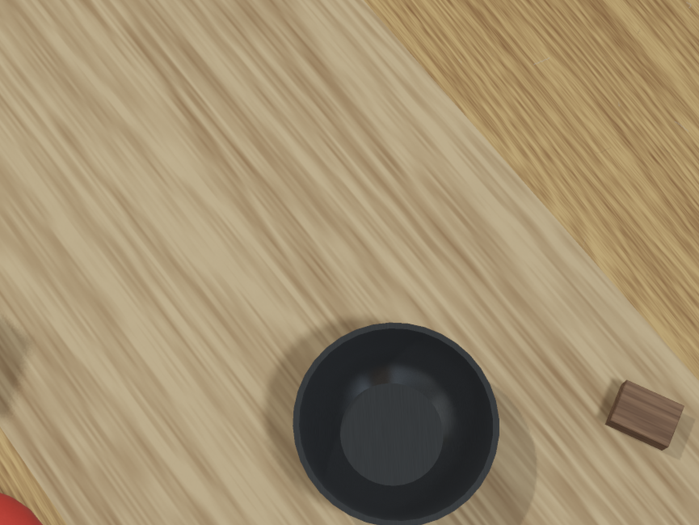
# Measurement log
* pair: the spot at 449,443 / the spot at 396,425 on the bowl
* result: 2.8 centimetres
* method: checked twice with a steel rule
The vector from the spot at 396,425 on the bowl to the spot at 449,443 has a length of 2.8 centimetres.
